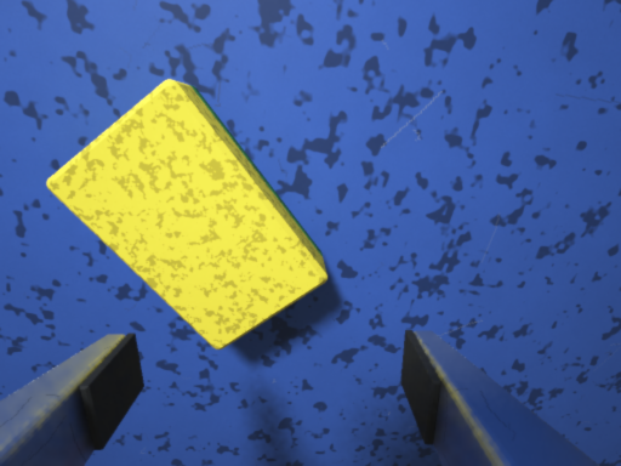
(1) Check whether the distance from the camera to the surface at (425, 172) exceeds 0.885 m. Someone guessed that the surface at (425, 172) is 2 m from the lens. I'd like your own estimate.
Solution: no
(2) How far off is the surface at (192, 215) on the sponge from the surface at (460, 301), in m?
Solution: 0.139 m
